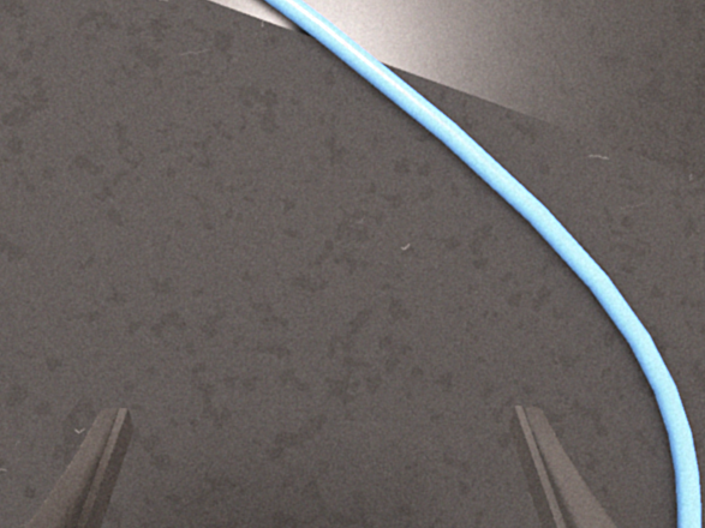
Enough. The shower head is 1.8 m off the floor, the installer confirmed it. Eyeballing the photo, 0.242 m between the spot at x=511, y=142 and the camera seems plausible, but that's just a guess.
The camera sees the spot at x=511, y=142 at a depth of 0.193 m.
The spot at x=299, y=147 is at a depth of 0.184 m.
